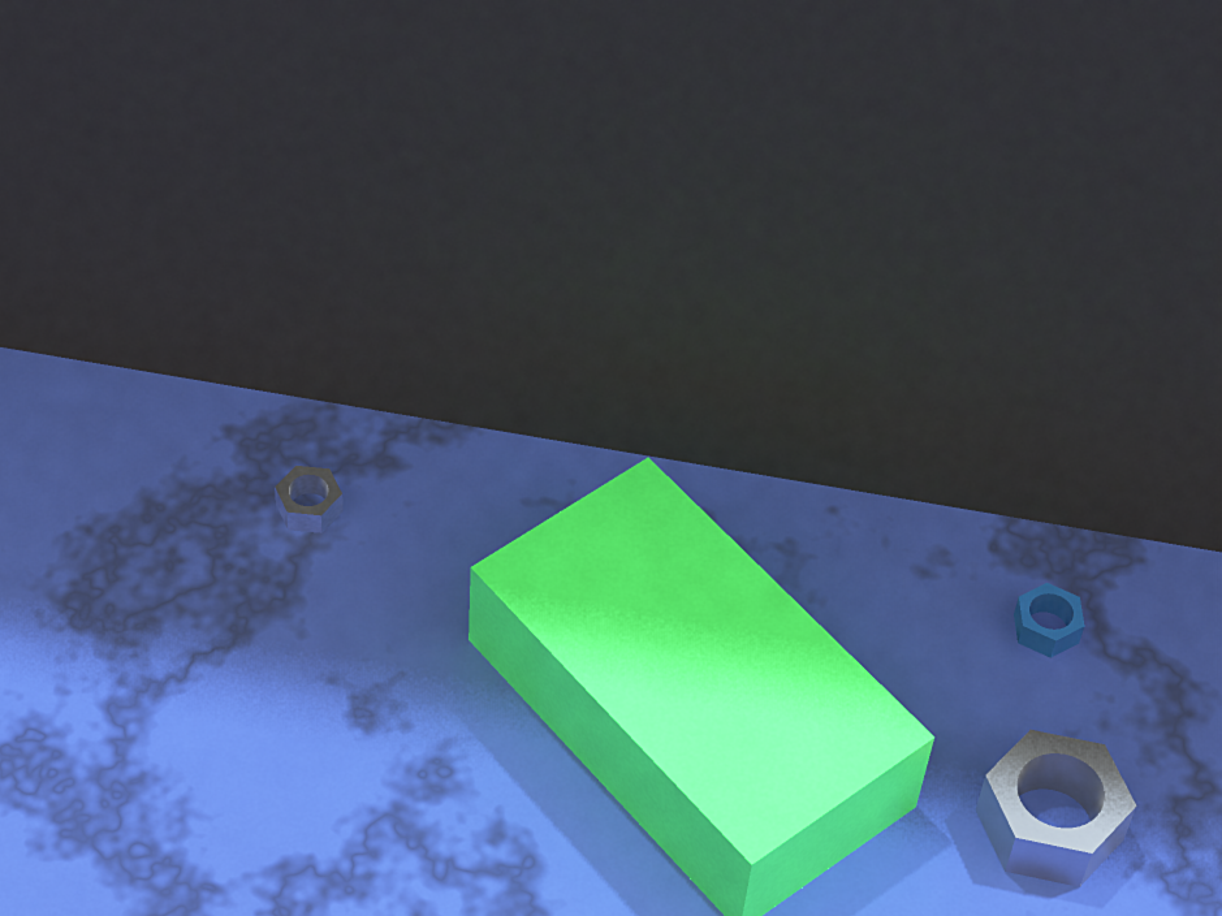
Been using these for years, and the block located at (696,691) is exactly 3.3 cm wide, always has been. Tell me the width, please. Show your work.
Real size = 3.3 cm (your figure)
So the width is 3.3 cm.
